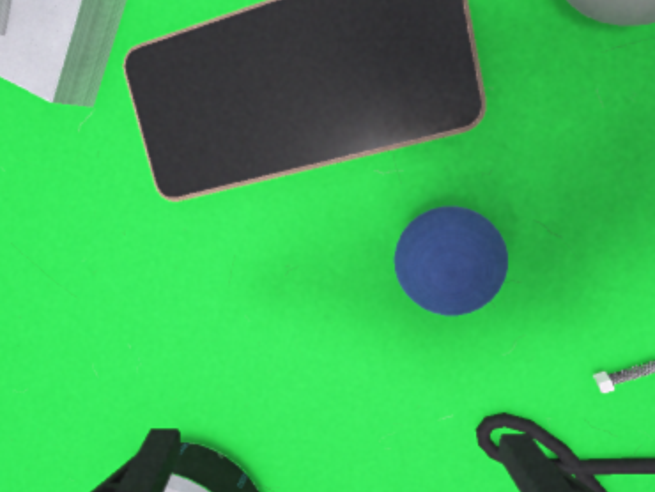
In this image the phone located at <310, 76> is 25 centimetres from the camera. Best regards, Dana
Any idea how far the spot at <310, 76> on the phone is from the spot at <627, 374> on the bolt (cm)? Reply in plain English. I get 20.7 centimeters.
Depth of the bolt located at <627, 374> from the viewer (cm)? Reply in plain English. It's 25.3 centimeters away.
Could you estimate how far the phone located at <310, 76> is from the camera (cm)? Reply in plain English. The depth is 25 centimeters.
